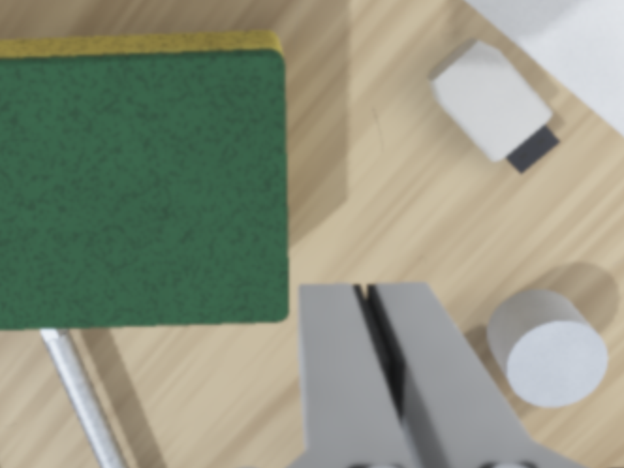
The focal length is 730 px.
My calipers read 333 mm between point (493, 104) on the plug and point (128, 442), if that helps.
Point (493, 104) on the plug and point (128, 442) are 333 mm apart.
